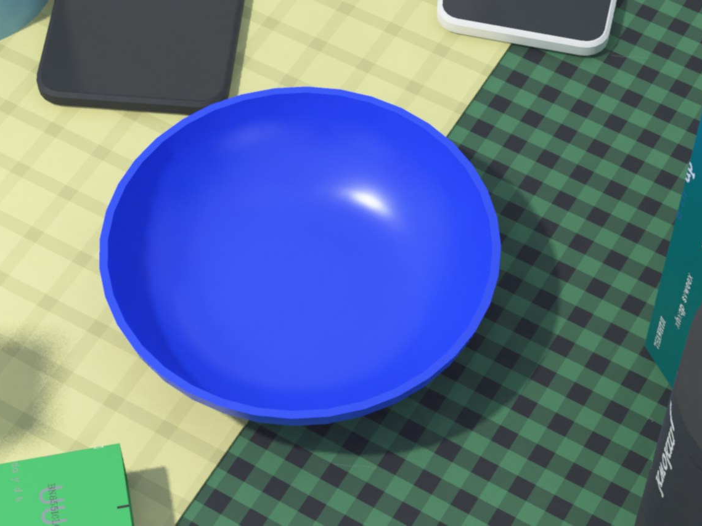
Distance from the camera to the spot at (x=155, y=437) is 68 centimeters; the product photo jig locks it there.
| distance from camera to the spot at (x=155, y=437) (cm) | 68 |
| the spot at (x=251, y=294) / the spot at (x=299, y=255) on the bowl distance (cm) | 2.6 |
